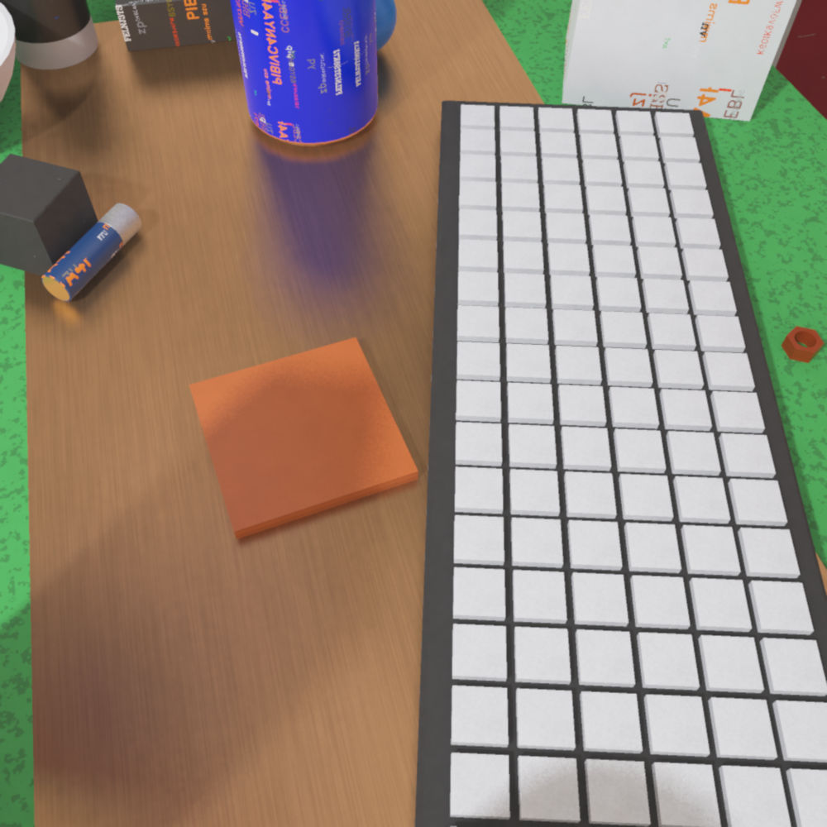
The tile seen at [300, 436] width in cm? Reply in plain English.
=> I'd put it at 6.8 centimeters.
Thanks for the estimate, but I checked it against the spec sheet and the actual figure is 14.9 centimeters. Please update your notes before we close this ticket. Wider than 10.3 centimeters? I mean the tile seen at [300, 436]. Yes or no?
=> yes
